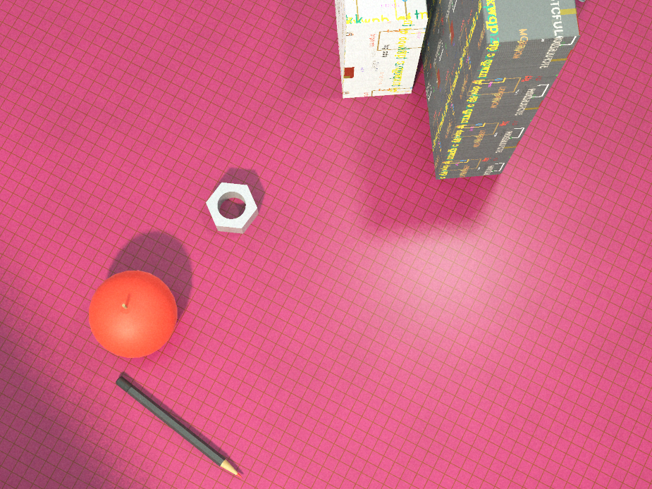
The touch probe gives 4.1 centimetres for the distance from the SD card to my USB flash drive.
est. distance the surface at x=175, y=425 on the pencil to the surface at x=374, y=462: 16.9 centimetres
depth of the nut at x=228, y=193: 92.4 centimetres
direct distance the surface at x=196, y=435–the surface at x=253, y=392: 5.9 centimetres
